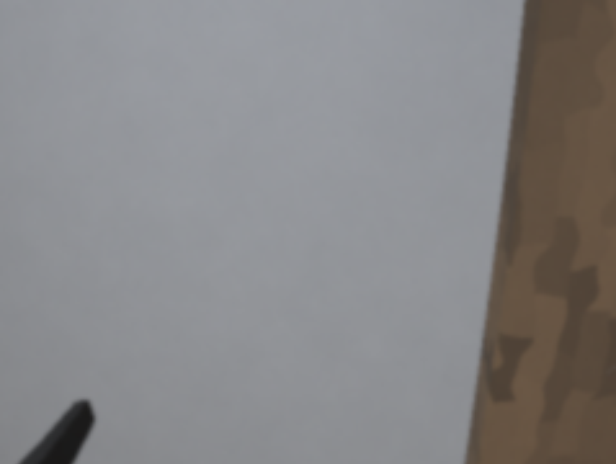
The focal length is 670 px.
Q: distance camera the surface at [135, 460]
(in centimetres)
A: Roughly 143 centimeters.
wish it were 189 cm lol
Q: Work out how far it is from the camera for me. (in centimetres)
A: 143 centimeters.
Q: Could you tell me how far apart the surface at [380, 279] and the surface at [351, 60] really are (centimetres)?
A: Straight line: 38.5 centimeters.
